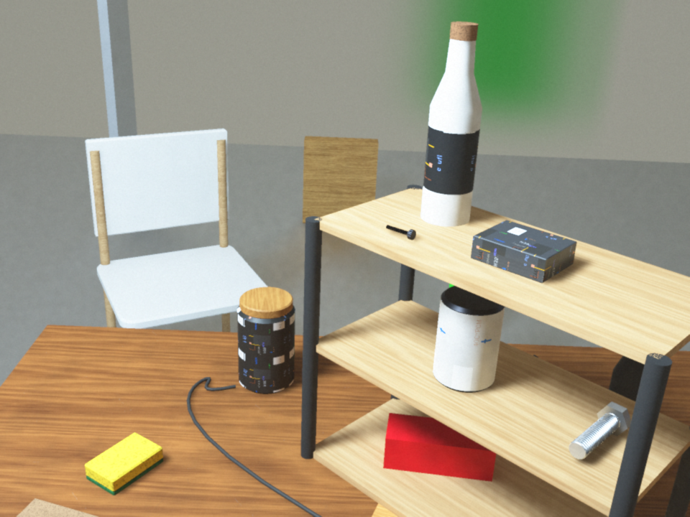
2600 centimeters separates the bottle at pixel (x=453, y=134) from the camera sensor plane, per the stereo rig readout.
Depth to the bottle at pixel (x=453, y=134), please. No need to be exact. That 2600 centimeters doesn't fit this picture. I'd estimate 86 centimeters.
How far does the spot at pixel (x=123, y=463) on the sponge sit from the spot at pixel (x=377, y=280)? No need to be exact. 242 centimeters
